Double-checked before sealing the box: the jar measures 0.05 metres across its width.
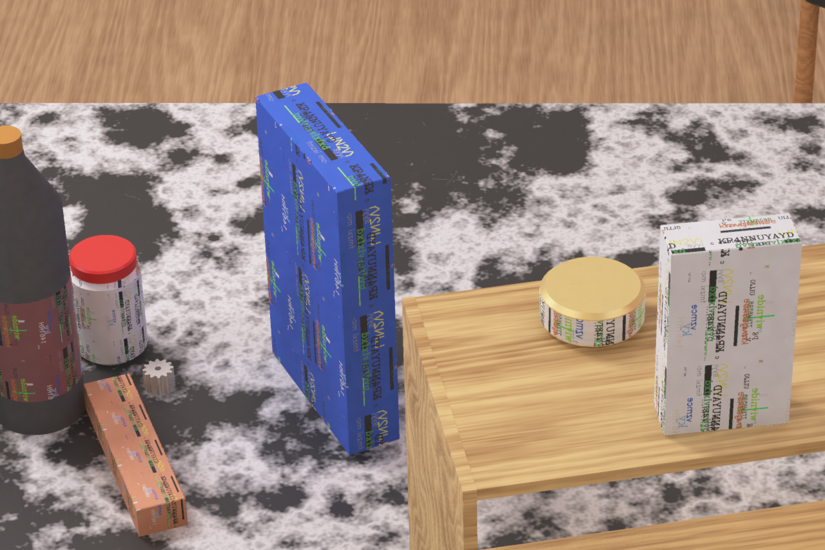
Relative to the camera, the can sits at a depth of 1.63 metres.
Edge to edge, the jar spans 0.05 metres.
